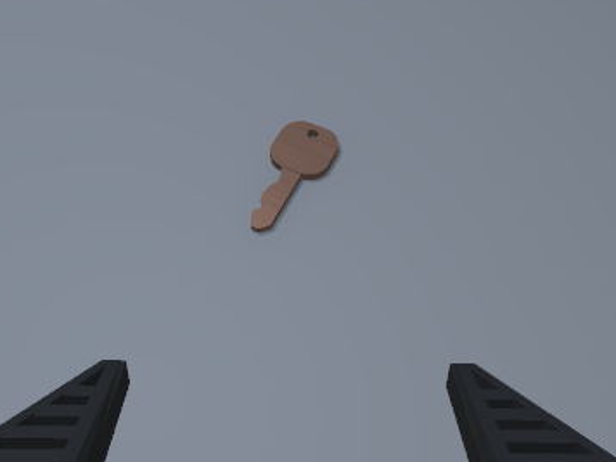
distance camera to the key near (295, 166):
0.21 m
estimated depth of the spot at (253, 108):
0.22 m
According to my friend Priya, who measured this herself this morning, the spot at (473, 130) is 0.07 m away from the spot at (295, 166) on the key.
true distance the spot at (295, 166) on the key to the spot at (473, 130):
0.07 m
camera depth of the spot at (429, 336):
0.19 m
